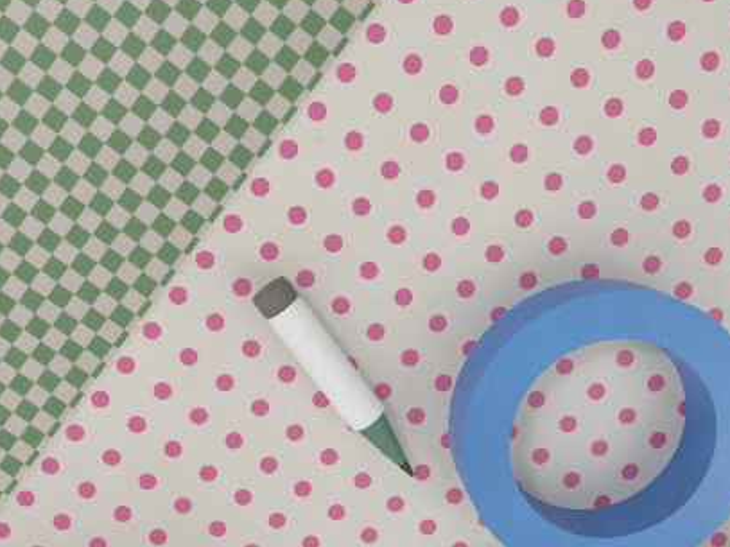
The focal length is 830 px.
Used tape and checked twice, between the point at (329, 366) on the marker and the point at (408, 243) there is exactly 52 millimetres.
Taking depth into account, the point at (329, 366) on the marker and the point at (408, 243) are 52 millimetres apart.
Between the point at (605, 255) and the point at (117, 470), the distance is 194 millimetres.
